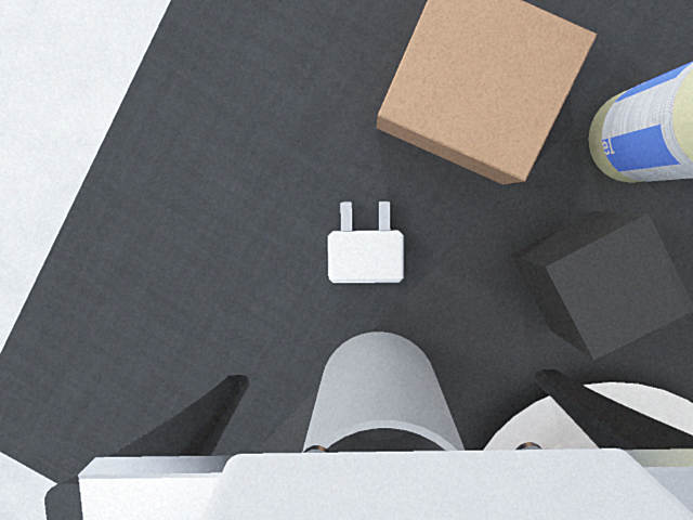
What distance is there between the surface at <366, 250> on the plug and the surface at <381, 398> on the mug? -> 97 millimeters
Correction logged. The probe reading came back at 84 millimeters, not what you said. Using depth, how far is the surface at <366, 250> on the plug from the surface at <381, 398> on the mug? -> 84 millimeters
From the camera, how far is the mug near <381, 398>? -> 160 millimeters
